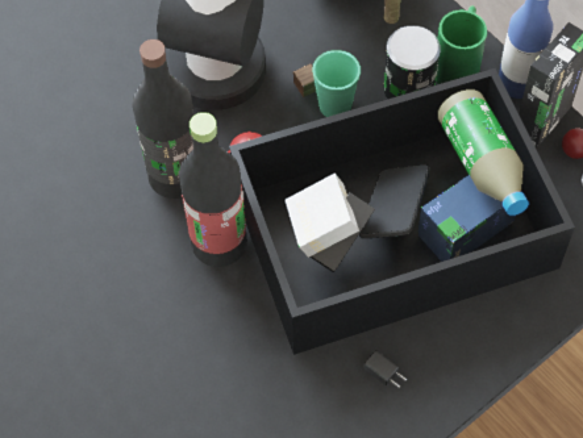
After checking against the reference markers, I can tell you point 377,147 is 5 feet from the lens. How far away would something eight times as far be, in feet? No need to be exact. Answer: 40 feet.
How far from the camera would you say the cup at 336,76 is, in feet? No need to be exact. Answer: 5 feet.
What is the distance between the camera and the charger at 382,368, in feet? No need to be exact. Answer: 5 feet.
